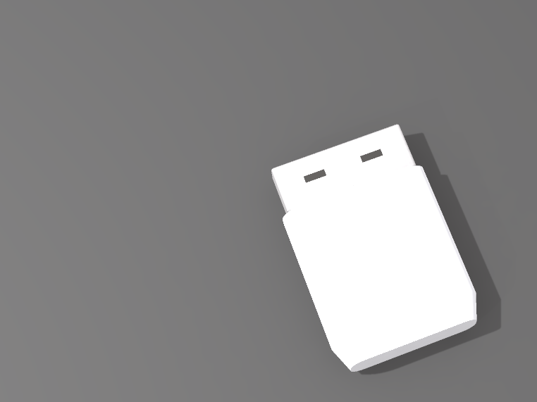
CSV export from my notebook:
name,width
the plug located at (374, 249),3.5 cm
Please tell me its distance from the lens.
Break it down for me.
Actual size ≈ 3.5 cm (as stated)
Opposite edges: (303, 274), (445, 220)
Size in the image = √((445 − 303)² + (274 − 220)²) = 152 px
Focal length ≈ 1420 px
Distance = focal length × actual size ÷ size in the image = 1420 × 3.5 ÷ 152 = 32.7 cm
